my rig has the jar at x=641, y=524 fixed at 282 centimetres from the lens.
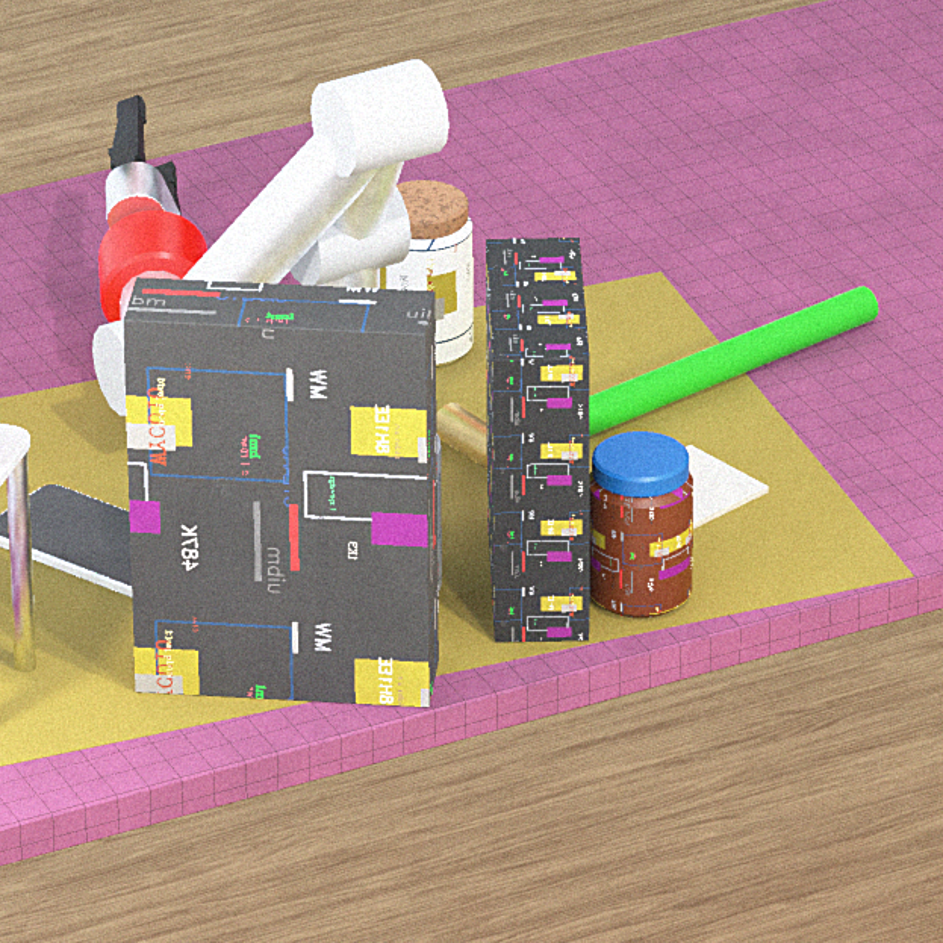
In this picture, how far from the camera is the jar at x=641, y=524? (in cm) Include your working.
Distance = 282.0 cm (from the question)
So the depth is 282.0 cm.
